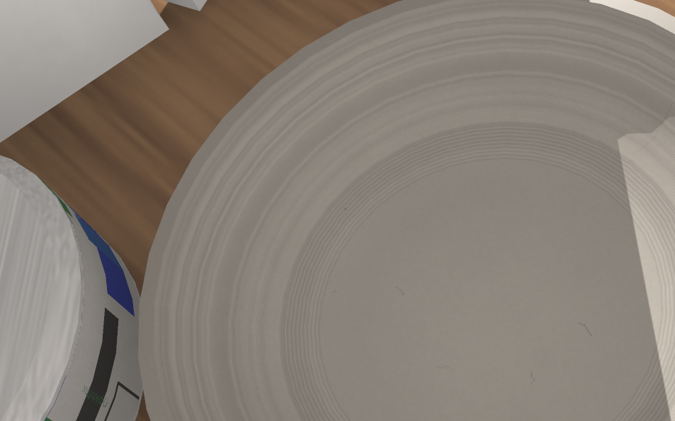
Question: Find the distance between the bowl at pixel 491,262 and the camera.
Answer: Approximately 221 mm

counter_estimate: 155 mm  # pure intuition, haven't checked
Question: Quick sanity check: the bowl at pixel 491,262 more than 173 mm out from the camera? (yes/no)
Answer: Yes

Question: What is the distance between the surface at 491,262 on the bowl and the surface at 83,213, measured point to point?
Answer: Approximately 95 mm

